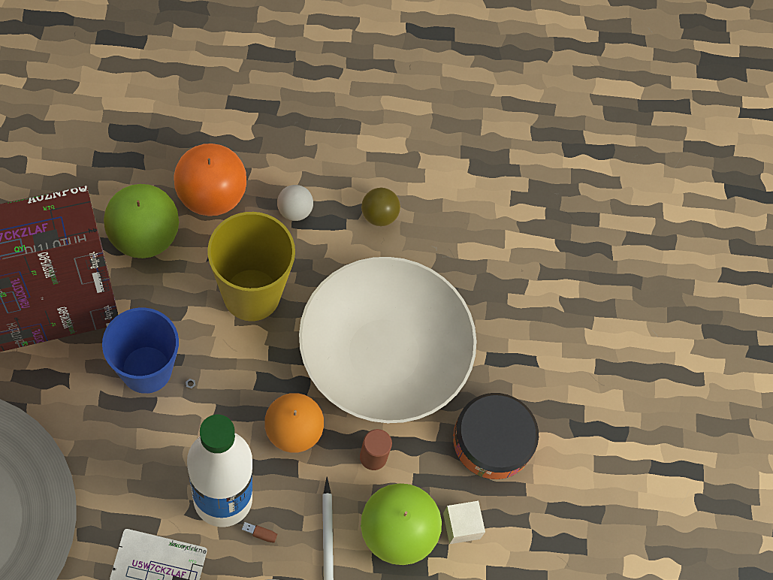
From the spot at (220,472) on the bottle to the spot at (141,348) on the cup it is 10.2 inches.
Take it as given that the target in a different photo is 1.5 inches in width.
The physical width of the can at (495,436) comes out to 3.3 inches.
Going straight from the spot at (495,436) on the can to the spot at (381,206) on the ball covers 11 inches.
